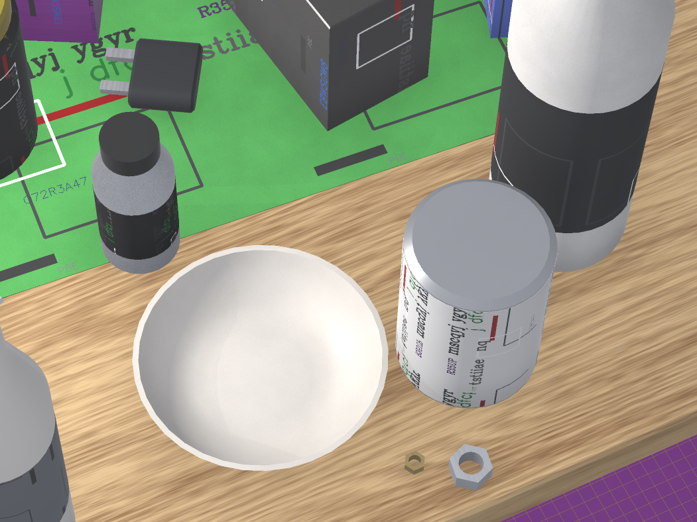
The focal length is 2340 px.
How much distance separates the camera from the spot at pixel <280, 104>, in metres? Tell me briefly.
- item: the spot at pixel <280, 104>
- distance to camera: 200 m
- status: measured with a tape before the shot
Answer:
Roughly 1.29 m. The 200 m figure must have the wrong number or unit.
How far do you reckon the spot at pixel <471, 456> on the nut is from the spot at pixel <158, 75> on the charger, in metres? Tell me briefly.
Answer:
roughly 0.278 m
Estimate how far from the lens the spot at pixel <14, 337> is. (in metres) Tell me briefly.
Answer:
About 1.214 m.
